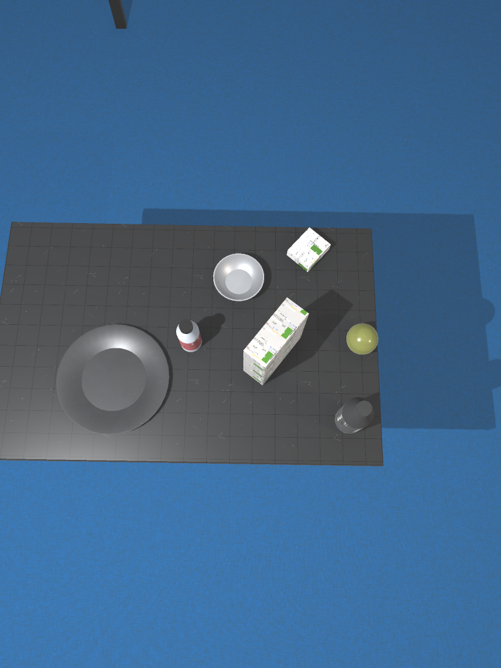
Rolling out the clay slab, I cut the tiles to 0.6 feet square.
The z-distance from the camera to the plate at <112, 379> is 4.3 feet.
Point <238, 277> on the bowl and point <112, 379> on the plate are 1.3 feet apart.
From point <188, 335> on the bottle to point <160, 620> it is 4.3 feet.
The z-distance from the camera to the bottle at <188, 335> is 4.1 feet.
